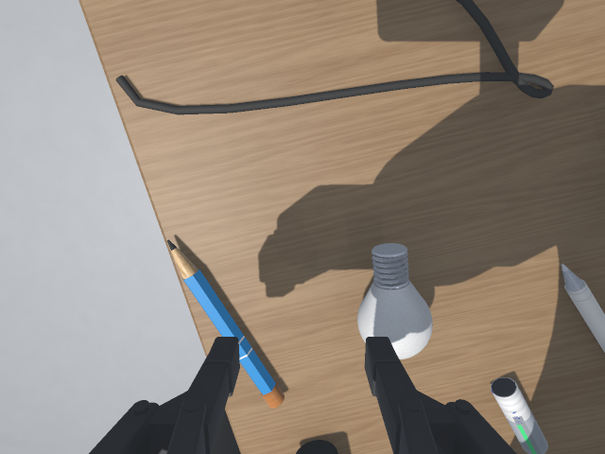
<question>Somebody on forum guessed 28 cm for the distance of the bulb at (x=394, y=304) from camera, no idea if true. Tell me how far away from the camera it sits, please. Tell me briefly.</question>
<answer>15.9 cm or so.</answer>
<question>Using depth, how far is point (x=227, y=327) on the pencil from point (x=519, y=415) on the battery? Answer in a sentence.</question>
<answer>I get 17.1 cm.</answer>
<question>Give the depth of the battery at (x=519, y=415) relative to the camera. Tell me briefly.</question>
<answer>Somewhere near 19.7 cm.</answer>
